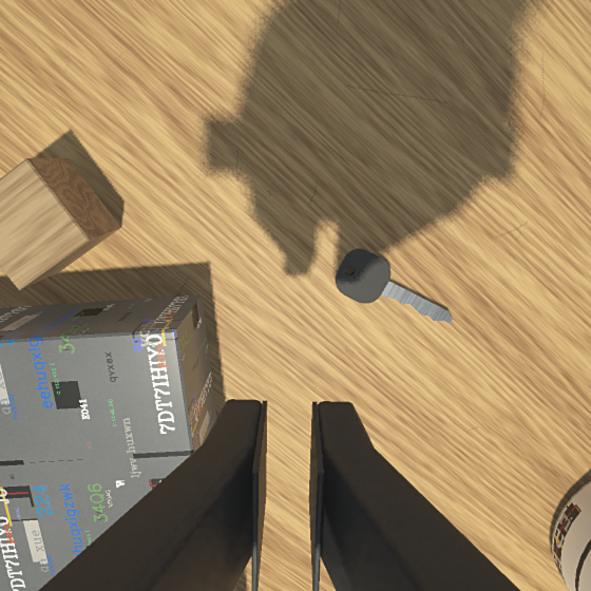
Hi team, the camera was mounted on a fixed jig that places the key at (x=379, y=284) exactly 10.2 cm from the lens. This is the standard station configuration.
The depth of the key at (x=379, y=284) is 10.2 cm.
